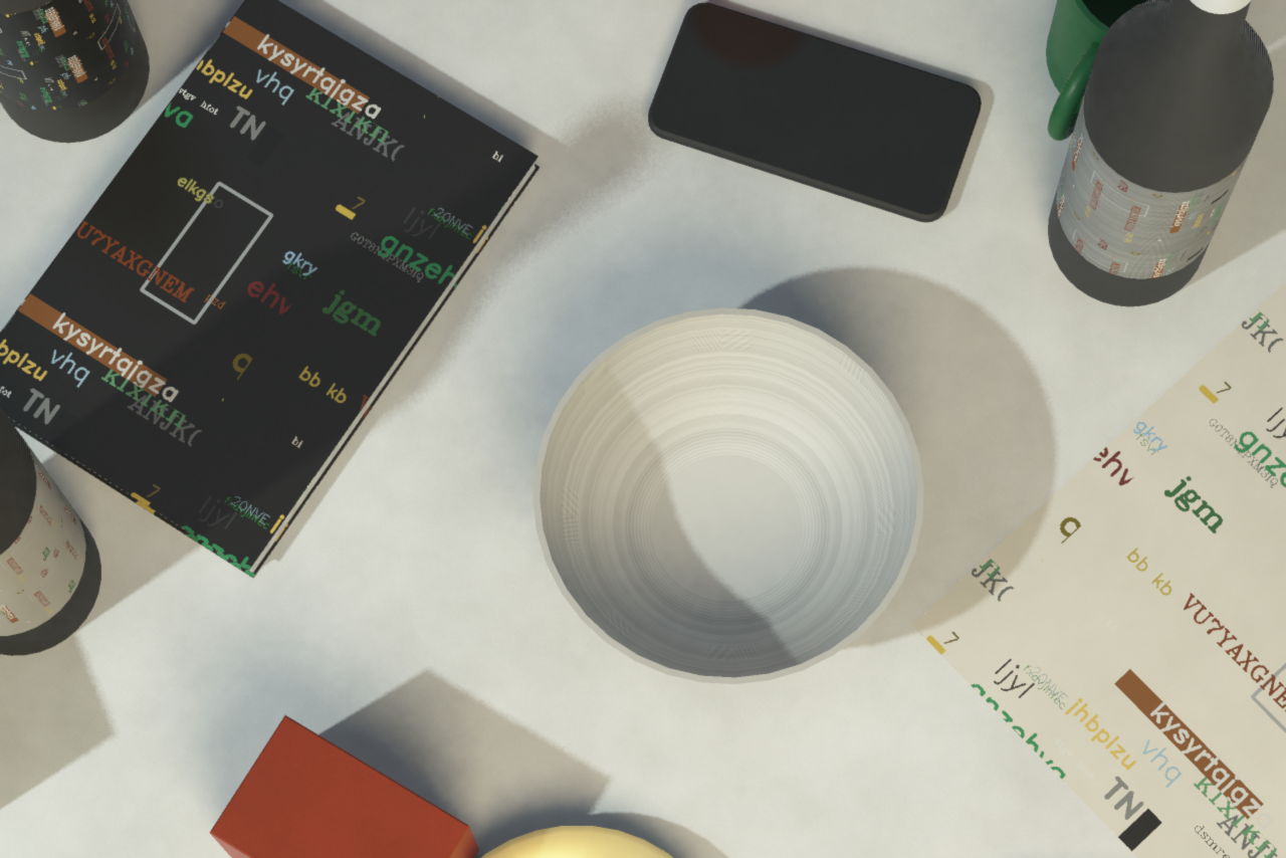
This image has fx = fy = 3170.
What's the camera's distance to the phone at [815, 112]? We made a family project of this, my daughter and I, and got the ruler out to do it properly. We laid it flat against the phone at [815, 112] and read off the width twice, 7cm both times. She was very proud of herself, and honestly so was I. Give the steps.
Actual size ≈ 7.0 cm, as given
Edge pixels: (792, 180), (836, 43)
Size in pixels = √((836 − 792)² + (180 − 43)²) = 144 px
Depth = focal length × actual size / size in pixels = 3170 × 7.0 / 144 = 154.1 cm
